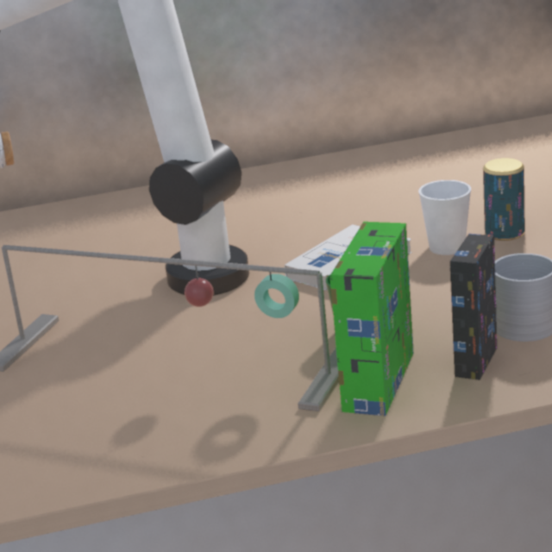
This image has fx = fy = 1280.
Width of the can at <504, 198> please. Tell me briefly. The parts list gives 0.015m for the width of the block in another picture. About 0.06m.
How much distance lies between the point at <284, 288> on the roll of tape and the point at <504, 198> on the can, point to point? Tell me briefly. Somewhere around 0.52m.
